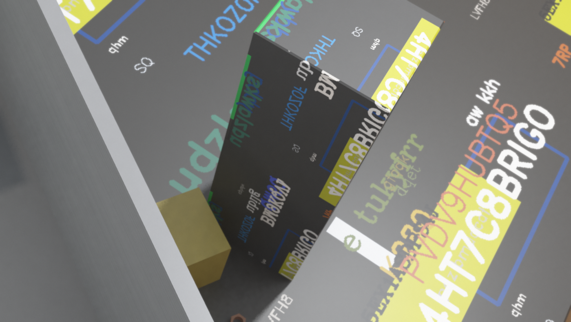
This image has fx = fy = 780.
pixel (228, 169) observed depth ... 46.7cm.
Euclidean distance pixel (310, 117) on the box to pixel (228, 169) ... 9.4cm.
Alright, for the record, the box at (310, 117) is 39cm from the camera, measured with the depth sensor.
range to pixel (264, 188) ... 46.1cm.
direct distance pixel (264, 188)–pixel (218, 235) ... 4.7cm.
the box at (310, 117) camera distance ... 39cm.
